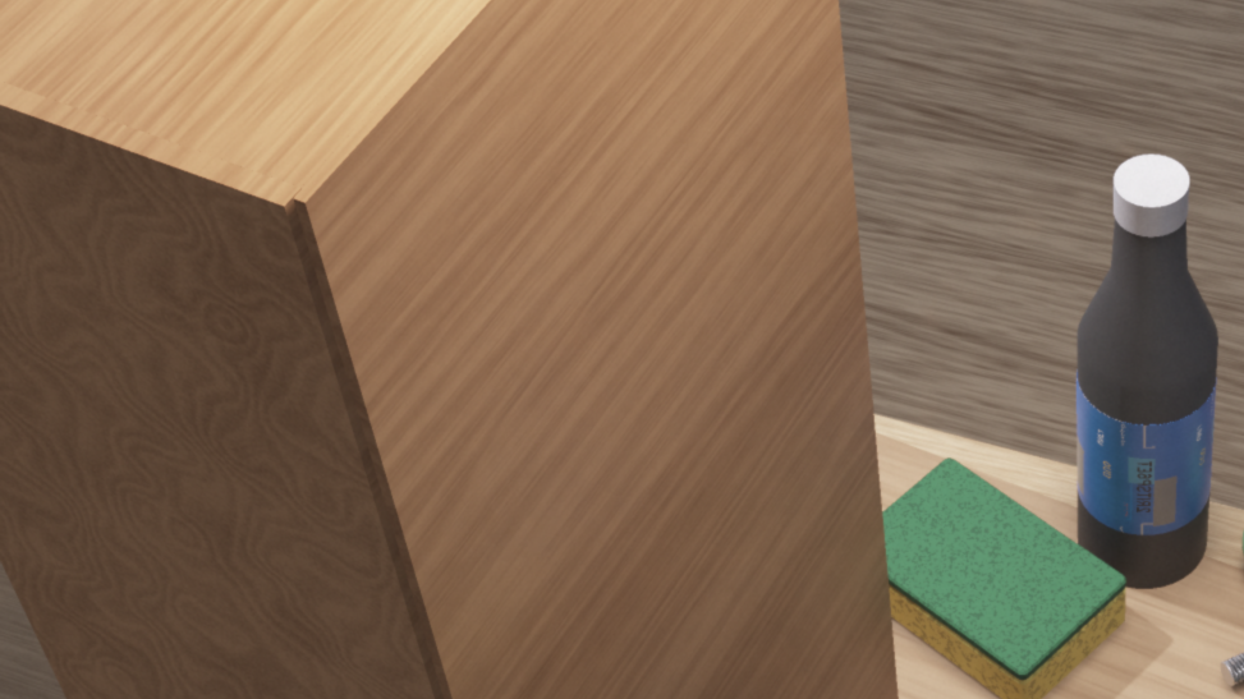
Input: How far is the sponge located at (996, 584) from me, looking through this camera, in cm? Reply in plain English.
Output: About 117 centimetres.
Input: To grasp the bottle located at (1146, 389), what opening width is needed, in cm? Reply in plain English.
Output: Around 6 centimetres across.
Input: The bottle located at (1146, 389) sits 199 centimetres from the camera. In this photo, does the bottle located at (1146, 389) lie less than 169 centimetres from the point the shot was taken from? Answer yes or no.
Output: no
